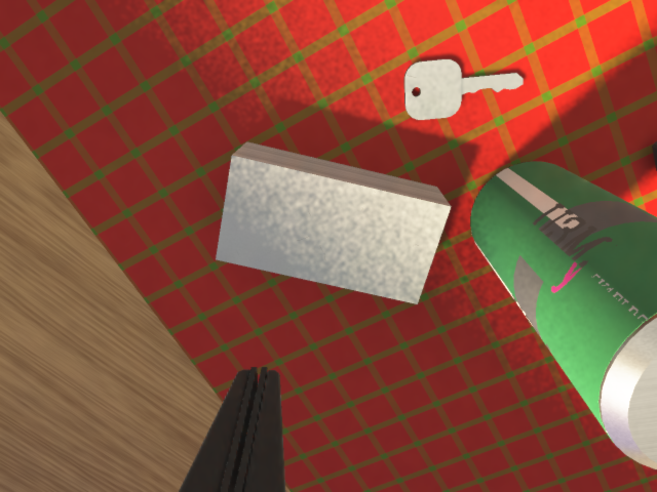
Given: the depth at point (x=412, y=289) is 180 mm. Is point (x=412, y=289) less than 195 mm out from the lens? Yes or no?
Yes.
